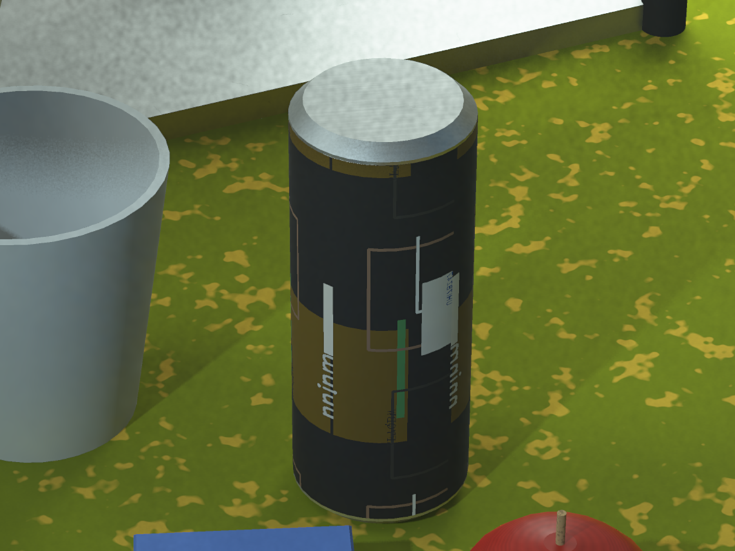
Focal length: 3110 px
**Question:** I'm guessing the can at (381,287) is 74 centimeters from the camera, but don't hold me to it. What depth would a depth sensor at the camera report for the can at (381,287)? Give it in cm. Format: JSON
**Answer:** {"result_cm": 87.1}

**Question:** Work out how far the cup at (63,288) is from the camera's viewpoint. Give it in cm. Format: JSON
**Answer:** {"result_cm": 90.2}

